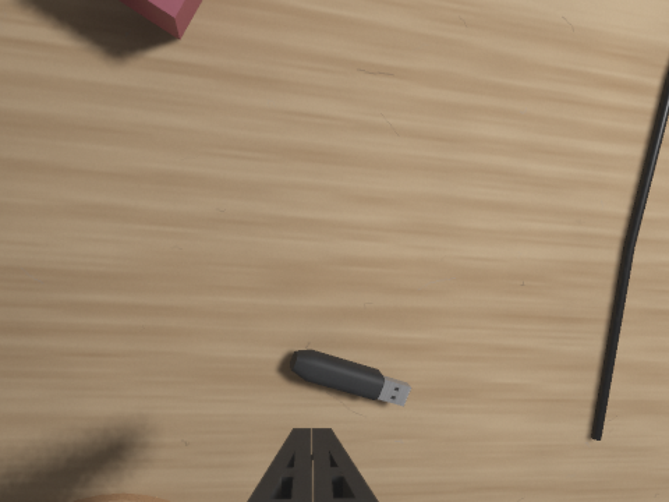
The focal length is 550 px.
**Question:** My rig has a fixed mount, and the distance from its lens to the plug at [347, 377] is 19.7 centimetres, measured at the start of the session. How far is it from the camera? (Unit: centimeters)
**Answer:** 19.7 cm.

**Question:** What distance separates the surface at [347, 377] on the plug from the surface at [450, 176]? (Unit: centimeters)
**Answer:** Straight line: 8.3 cm.

